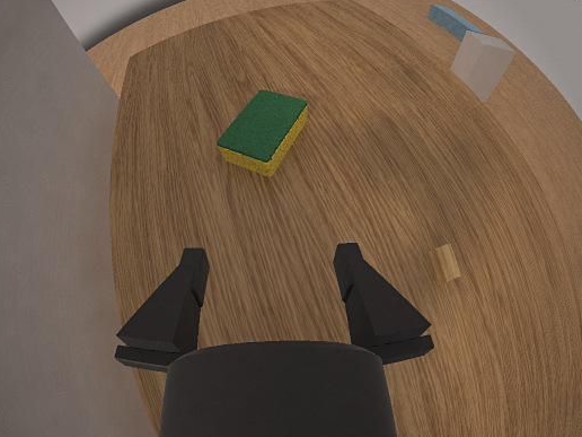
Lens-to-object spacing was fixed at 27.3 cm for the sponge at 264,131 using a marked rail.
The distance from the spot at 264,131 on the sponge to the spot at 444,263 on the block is 25.3 cm.
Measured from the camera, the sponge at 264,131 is 27.3 cm away.
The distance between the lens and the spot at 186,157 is 31.2 cm.
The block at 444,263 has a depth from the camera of 22.5 cm.
